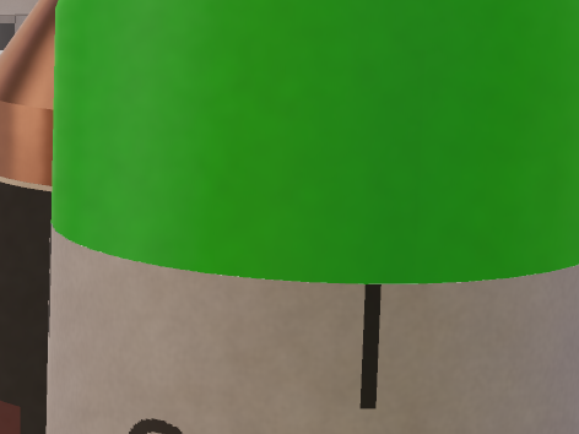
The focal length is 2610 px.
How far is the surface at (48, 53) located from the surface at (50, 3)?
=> 1.2 centimeters
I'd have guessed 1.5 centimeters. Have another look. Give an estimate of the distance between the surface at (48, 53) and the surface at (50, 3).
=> 1.2 centimeters
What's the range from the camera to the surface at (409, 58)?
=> 25 centimeters
